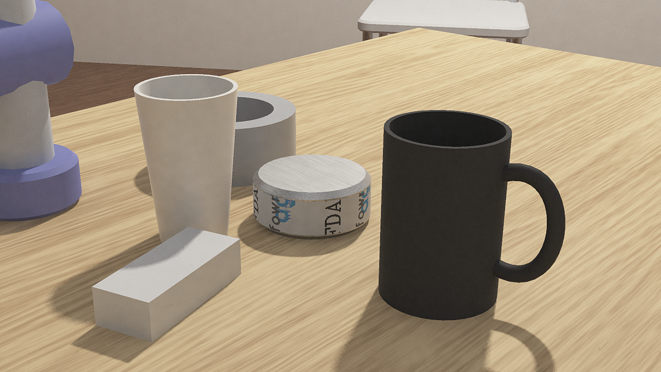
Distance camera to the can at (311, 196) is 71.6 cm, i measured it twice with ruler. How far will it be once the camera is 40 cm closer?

That would be 31.6 cm.

